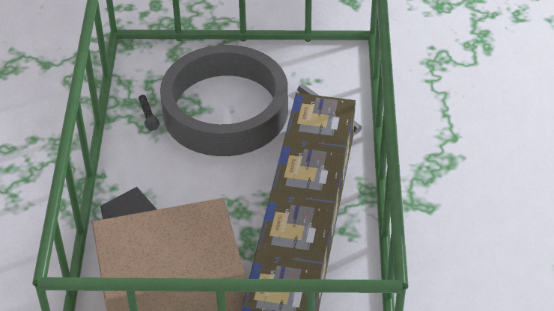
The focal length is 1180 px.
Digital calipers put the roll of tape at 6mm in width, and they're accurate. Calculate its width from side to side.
Roughly 92mm. The 6mm figure must have the wrong number or unit.

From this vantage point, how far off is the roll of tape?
835mm

